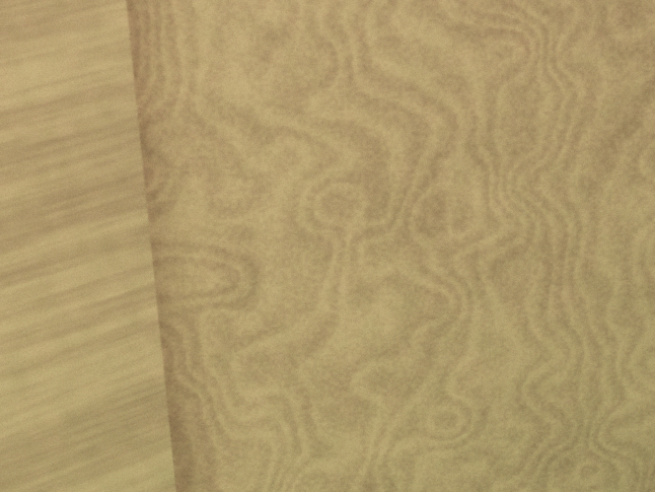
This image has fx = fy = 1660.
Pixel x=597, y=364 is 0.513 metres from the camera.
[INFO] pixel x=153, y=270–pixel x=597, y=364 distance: 0.144 metres
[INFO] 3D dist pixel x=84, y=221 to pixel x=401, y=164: 0.091 metres
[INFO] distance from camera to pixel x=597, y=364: 0.513 metres
